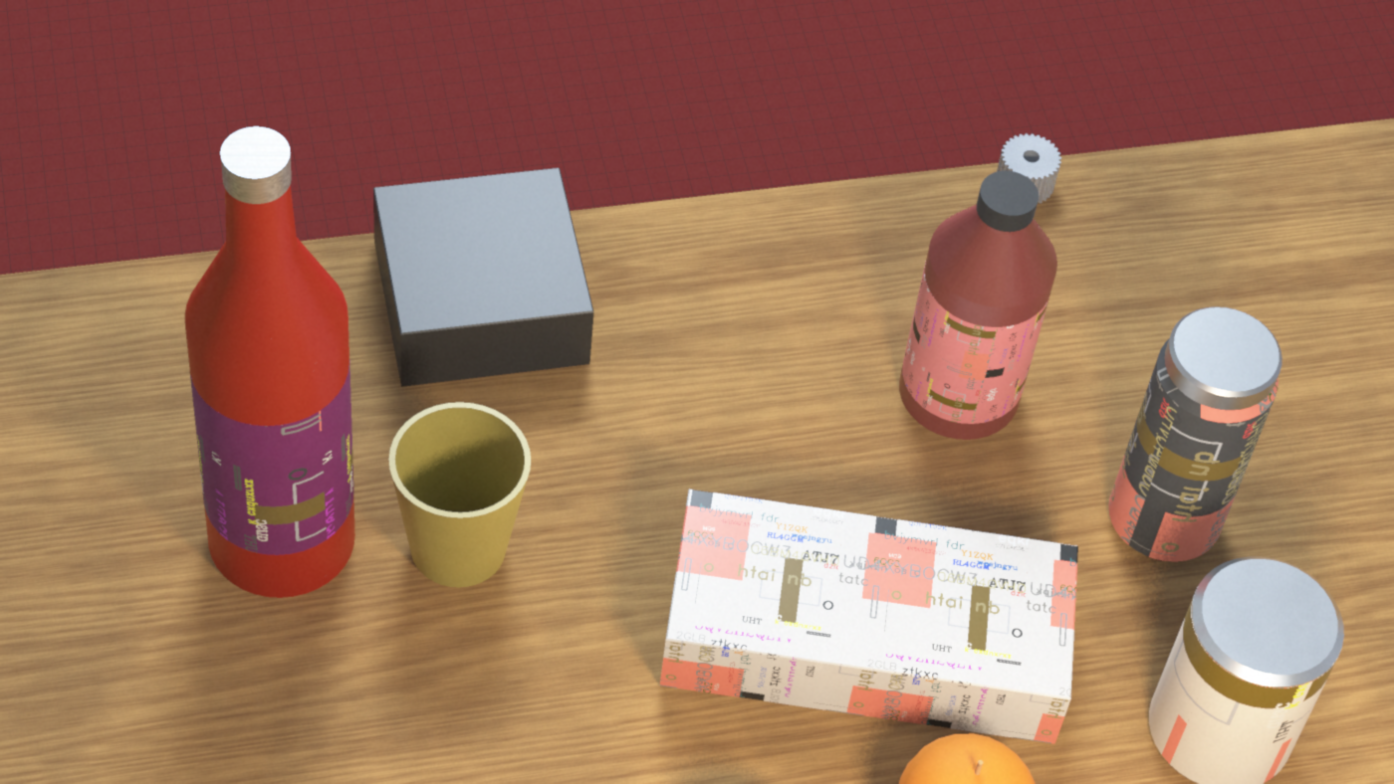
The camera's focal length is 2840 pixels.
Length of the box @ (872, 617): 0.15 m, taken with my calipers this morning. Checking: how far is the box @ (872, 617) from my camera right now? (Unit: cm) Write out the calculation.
Physical size = 15.0 cm (your figure)
Edges: (674, 587), (1072, 645)
Apparent size = sqrt((1072 - 674)^2 + (645 - 587)^2) = 402 px
Distance from the camera = focal length * physical size / apparent size = 2840 * 15.0 / 402 = 106.0 cm
